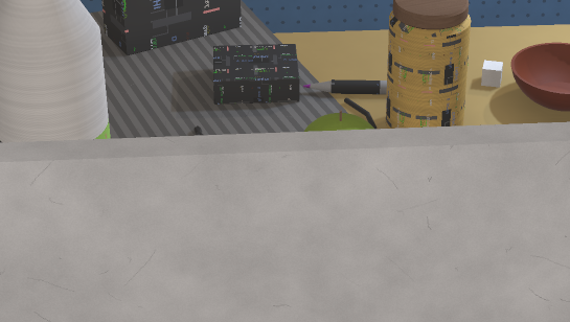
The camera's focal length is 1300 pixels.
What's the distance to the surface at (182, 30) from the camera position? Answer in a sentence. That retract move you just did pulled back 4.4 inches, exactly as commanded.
It's roughly 58.2 inches from the lens.

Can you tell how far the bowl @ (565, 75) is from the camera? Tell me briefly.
About 54.9 inches from the camera.

